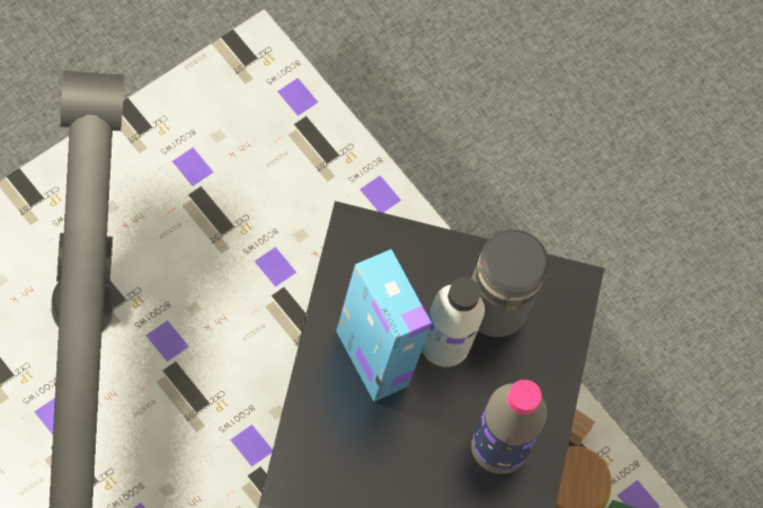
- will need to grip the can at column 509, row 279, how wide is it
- That'd be about 6 centimetres.
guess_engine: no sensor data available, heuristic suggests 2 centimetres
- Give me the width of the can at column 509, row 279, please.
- Looks like 6 centimetres.
